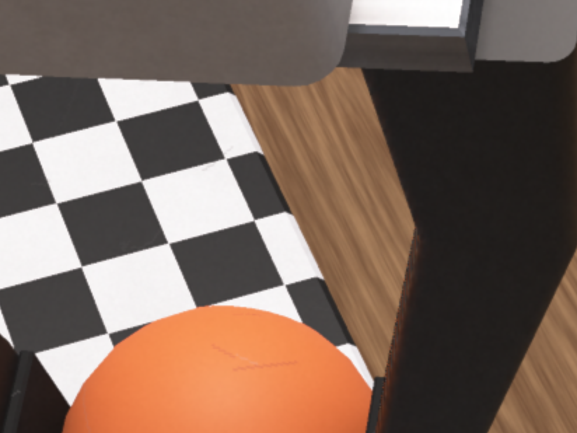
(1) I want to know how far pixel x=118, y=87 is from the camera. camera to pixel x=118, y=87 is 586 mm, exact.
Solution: 586 mm
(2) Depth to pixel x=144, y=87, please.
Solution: 586 mm
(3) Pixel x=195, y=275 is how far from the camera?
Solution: 545 mm
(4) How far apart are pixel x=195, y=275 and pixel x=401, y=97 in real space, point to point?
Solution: 359 mm
